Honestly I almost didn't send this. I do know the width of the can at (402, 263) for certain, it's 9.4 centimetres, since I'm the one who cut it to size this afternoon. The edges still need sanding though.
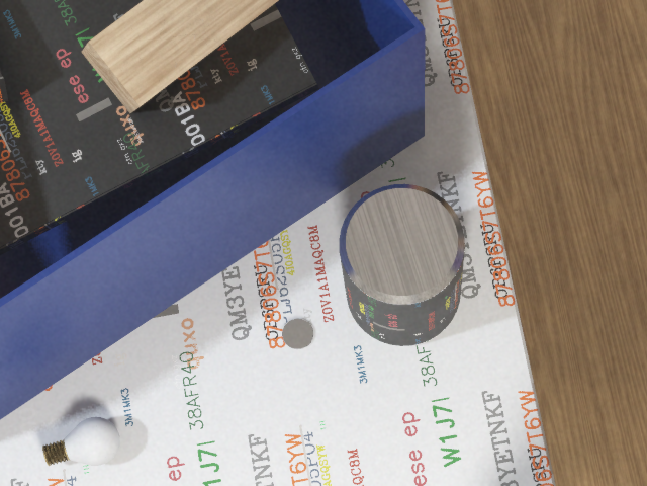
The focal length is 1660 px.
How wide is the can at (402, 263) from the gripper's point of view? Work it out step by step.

Real size = 9.4 cm (as stated)
So the width is 9.4 cm.
